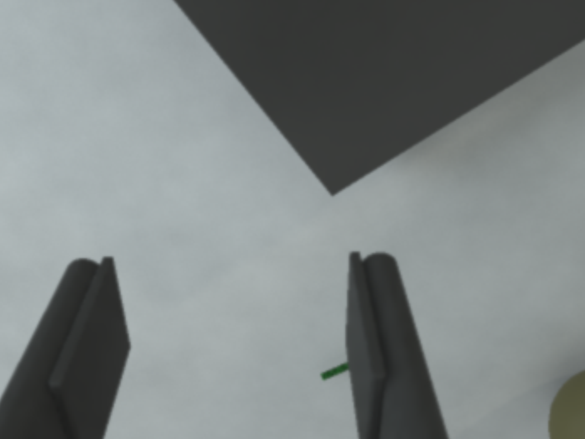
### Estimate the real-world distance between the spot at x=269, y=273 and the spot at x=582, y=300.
141 mm

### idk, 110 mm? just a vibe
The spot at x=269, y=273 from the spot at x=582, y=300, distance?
141 mm

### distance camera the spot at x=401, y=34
159 mm

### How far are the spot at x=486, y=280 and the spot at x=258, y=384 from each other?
120 mm

